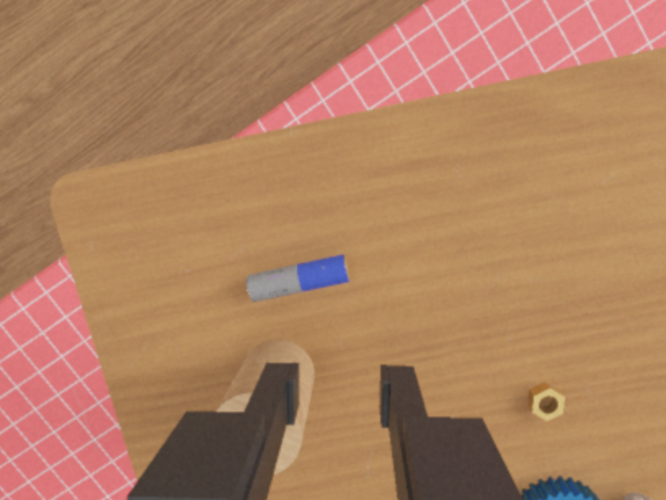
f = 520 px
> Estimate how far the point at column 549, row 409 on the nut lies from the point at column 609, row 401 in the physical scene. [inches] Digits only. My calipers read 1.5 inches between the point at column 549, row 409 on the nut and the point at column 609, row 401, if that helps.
1.5
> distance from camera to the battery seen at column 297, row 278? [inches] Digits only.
11.3
